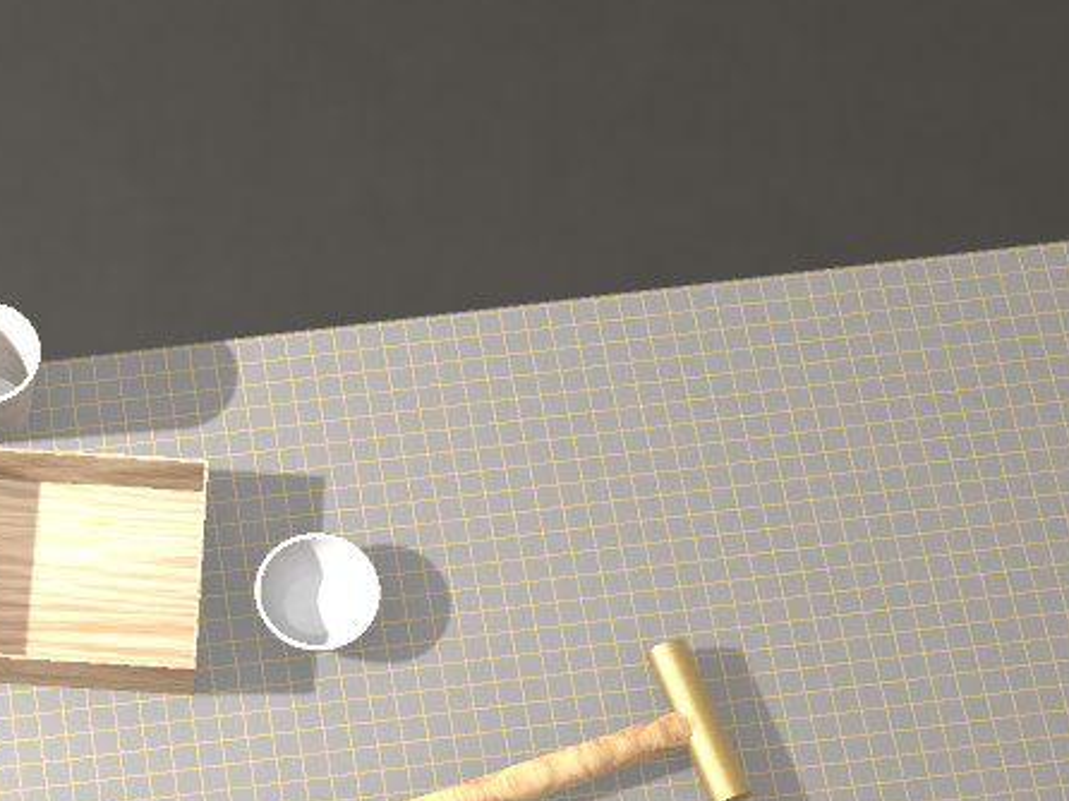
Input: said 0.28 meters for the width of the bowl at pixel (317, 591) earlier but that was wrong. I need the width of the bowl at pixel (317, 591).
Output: About 0.08 meters.
